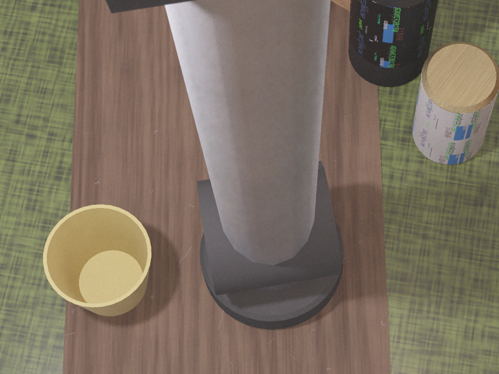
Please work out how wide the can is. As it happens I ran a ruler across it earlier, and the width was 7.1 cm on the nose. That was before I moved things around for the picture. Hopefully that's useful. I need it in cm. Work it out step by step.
Actual span ≈ 7.1 cm (as stated)
No estimate is needed, so the answer is 7.1 cm.
